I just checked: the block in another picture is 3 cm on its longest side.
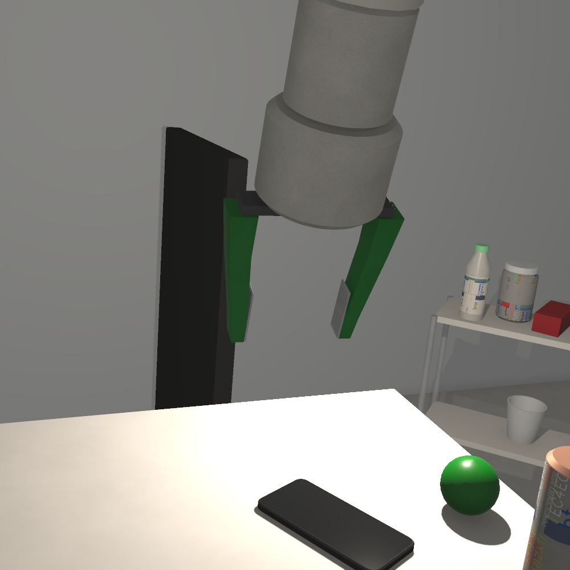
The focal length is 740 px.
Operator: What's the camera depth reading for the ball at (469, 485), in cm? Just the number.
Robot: 69.9
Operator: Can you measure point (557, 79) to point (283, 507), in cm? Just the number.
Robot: 280.9
